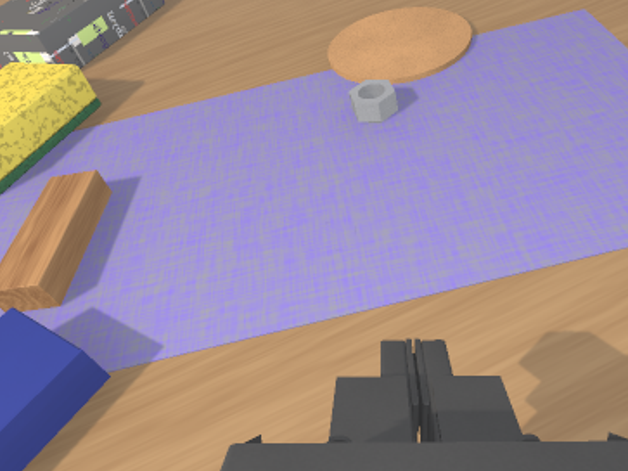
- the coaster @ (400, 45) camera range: 372 mm
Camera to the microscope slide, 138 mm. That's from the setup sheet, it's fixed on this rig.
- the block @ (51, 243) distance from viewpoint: 284 mm
